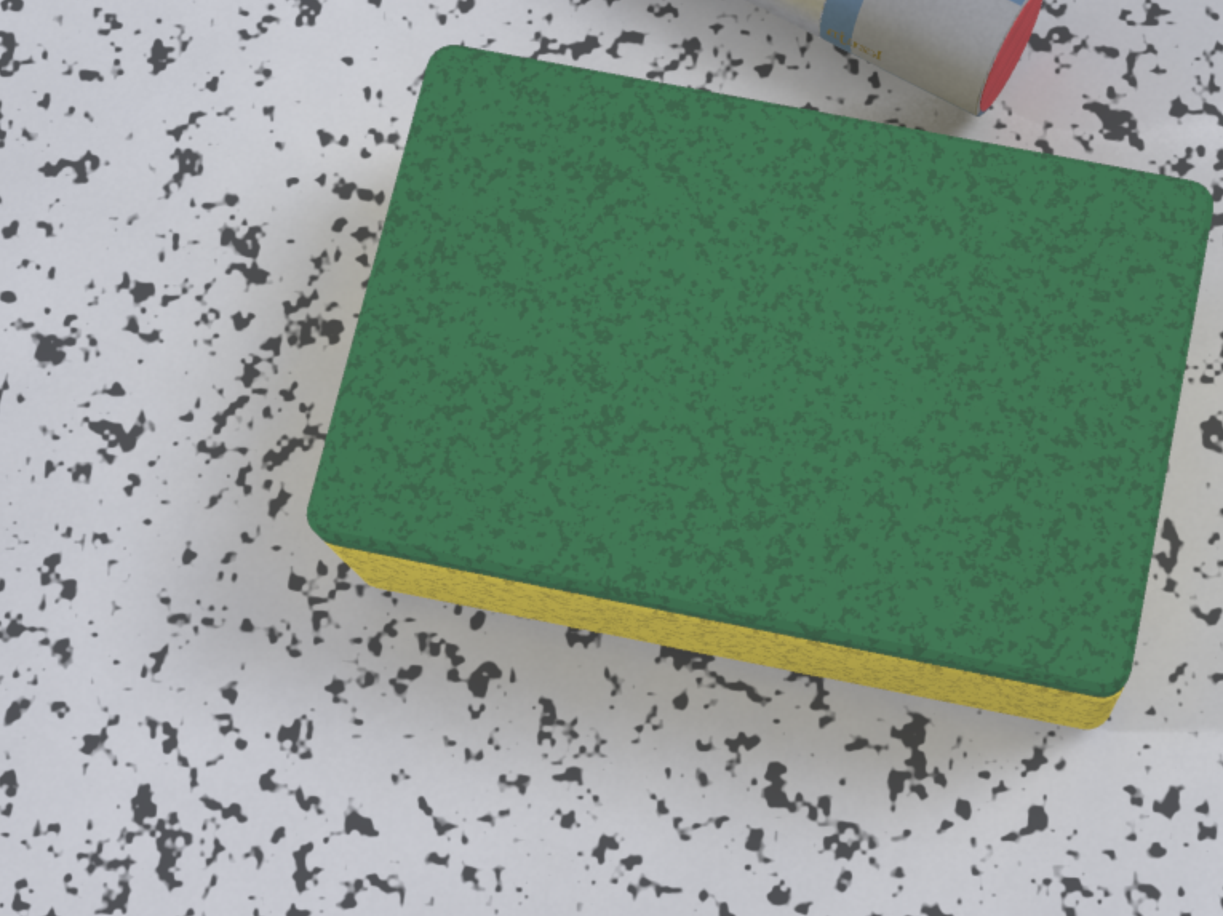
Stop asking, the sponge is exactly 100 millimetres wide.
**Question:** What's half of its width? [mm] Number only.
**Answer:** 50

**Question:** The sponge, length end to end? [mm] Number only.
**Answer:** 144

